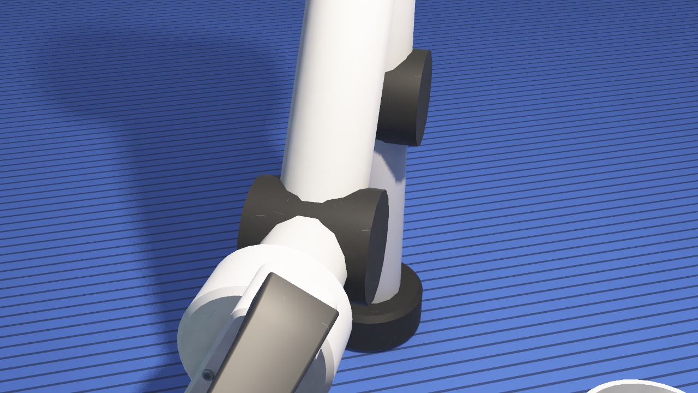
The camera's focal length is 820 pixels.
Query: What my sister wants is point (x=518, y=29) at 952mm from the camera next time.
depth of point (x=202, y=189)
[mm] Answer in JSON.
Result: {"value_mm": 824}
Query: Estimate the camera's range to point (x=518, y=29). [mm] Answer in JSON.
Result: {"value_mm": 1184}
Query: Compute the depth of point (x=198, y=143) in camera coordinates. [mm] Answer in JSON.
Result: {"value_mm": 901}
